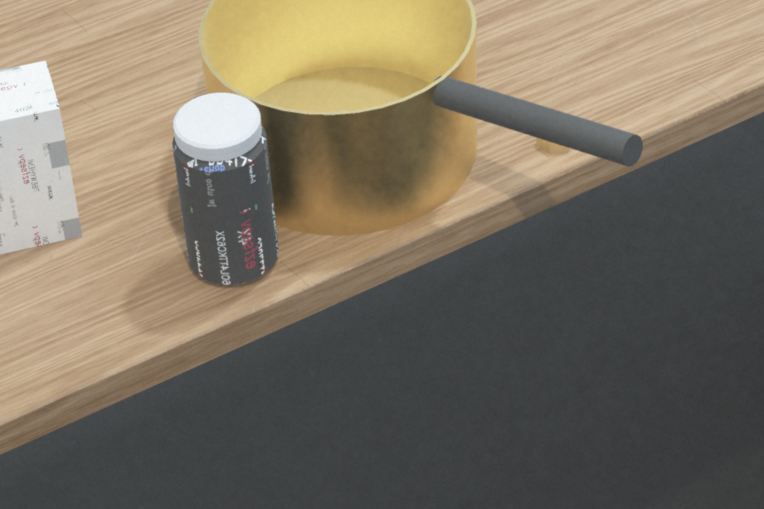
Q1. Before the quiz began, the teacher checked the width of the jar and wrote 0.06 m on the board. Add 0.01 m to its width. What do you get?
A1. 0.07 m

